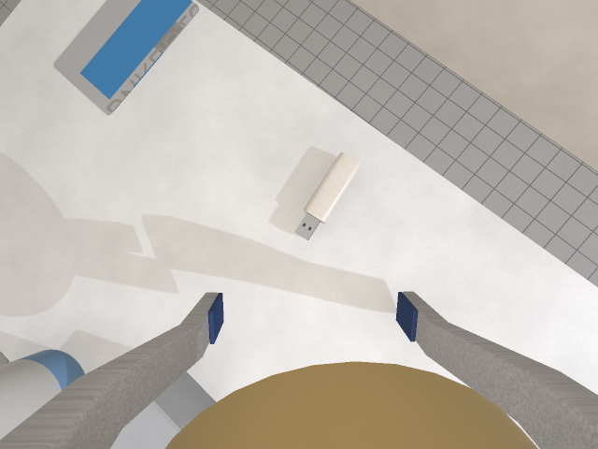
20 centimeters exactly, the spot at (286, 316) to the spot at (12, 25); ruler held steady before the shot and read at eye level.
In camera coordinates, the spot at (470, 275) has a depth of 11.1 centimeters.
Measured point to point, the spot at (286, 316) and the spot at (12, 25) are 20 centimeters apart.
